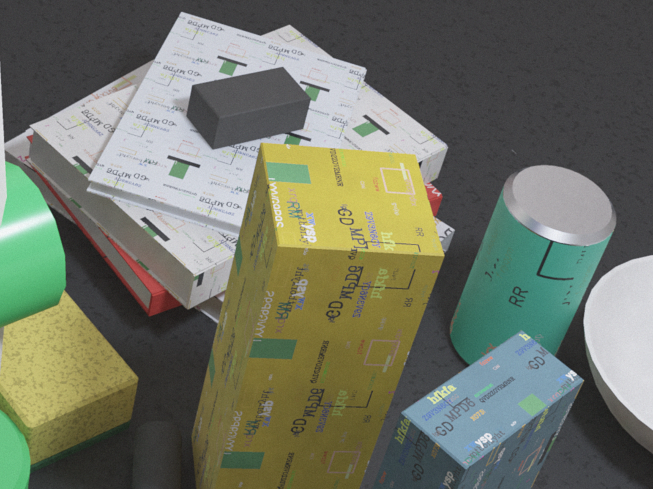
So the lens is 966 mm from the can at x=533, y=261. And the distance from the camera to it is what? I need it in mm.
966 mm
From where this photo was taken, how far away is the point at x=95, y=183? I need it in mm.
approximately 984 mm
